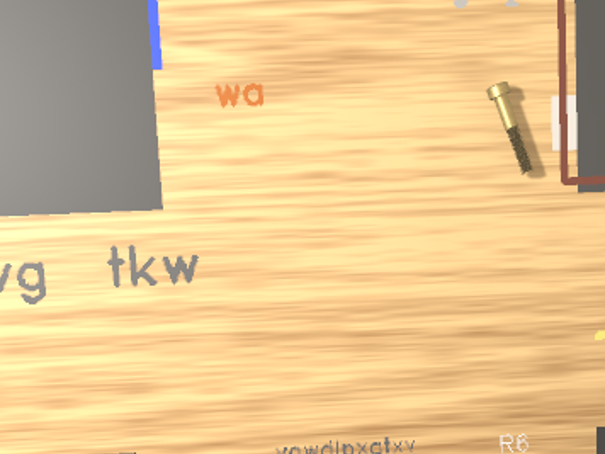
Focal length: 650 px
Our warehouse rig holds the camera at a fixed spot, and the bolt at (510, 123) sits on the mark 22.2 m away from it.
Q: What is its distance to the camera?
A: It looks closer to 22.2 centimetres, so I'd double-check that 22.2 m.
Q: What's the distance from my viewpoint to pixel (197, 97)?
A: Roughly 23.8 centimetres.
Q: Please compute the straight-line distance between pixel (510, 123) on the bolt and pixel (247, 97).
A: About 9.2 centimetres.
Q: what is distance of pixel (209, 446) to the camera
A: 23.8 centimetres or so.
